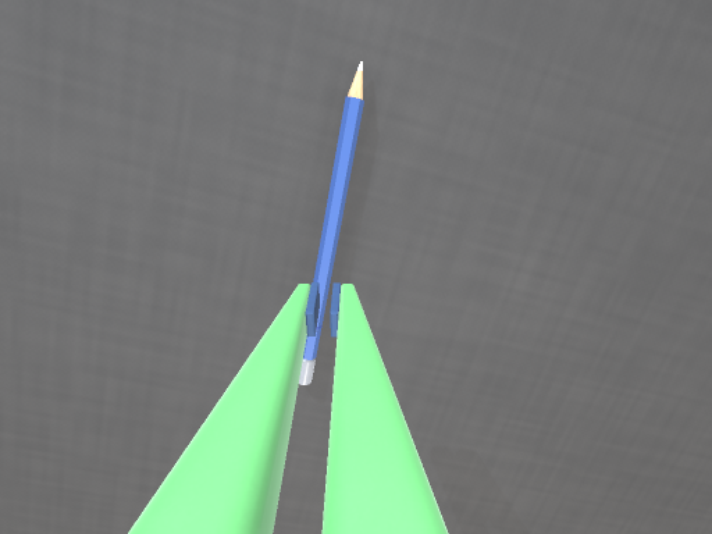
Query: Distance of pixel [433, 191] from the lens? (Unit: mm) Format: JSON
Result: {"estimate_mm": 162}
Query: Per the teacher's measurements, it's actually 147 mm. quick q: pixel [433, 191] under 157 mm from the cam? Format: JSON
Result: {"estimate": true}
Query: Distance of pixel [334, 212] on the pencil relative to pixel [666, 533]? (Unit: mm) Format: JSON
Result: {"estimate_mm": 253}
